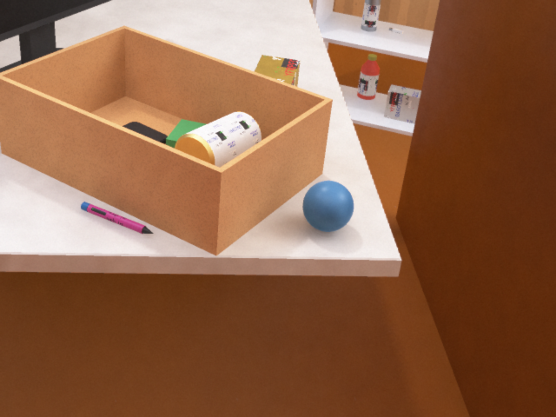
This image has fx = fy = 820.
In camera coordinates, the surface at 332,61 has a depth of 318.9 centimeters.
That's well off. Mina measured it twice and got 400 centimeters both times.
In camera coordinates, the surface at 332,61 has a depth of 400 centimeters.
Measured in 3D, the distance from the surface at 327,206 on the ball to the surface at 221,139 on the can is 21.4 centimeters.
